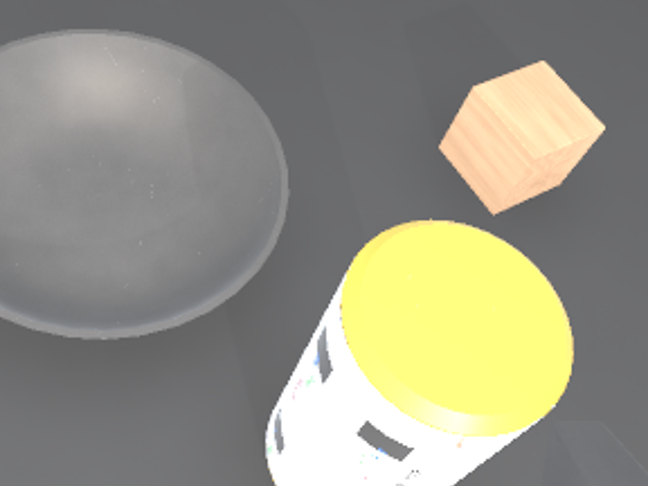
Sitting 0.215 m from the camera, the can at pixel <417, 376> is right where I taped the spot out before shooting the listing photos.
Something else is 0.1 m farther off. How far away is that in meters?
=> 0.315 m
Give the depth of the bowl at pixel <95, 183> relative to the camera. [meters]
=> 0.362 m
